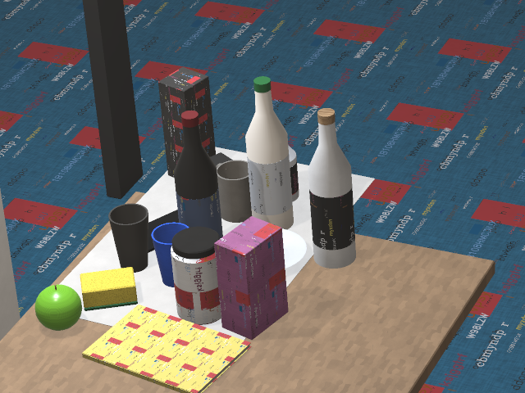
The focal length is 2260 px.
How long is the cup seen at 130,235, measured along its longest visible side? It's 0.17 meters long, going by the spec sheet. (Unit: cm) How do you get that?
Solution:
Actual span ≈ 17.0 cm, as given
So the length is 17.0 cm.
